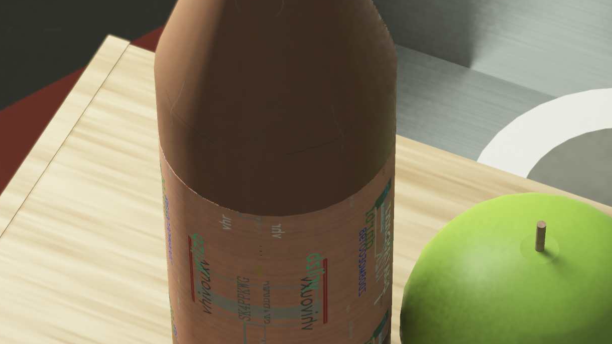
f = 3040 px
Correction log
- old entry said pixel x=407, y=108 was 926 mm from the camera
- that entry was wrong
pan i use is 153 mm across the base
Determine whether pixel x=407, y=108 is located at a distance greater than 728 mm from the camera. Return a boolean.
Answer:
True
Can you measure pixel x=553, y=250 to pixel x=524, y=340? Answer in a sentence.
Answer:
That's roughly 26 mm.
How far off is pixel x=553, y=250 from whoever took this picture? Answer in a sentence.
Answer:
The depth is 800 mm.
